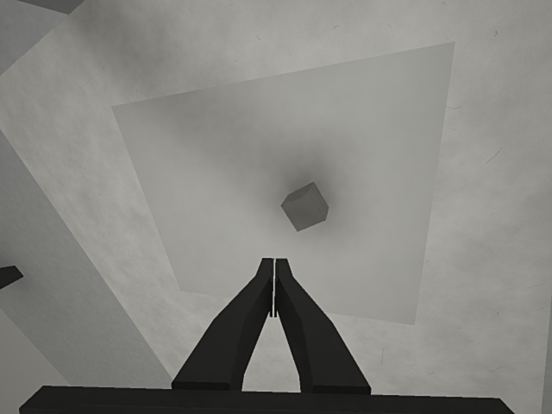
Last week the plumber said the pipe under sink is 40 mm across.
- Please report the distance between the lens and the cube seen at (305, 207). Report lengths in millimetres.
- 269 millimeters
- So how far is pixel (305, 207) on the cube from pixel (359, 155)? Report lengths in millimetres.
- 84 millimeters
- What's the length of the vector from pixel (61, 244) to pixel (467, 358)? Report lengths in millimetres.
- 2557 millimeters
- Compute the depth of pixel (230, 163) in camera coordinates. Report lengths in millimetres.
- 319 millimeters
